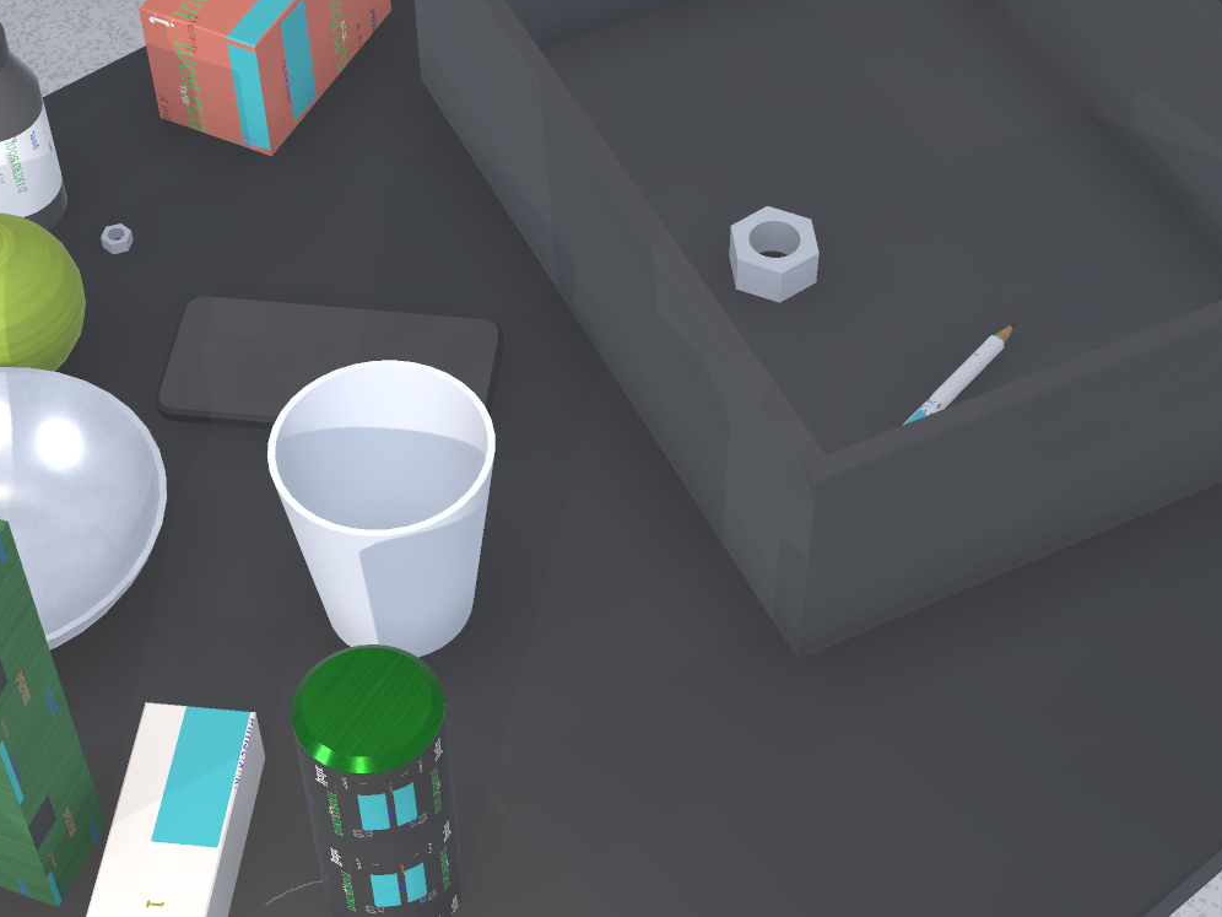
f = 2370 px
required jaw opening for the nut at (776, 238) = 4.1 centimetres
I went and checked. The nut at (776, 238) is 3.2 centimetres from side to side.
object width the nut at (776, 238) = 3.2 centimetres
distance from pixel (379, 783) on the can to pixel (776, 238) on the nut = 32.7 centimetres
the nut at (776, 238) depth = 89 centimetres
